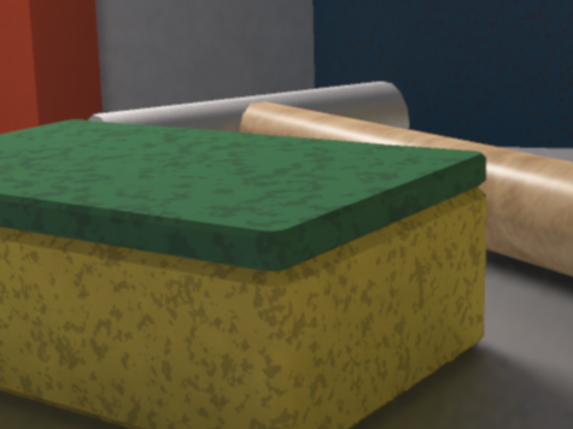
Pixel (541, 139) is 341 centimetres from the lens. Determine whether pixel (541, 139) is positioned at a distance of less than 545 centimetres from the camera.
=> Yes.
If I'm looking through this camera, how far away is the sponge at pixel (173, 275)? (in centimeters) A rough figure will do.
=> The depth is 16 centimetres.
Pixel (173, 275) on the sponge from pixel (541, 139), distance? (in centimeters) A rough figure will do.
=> It comes to 334 centimetres.
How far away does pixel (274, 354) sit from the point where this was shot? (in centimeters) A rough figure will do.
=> The depth is 16 centimetres.
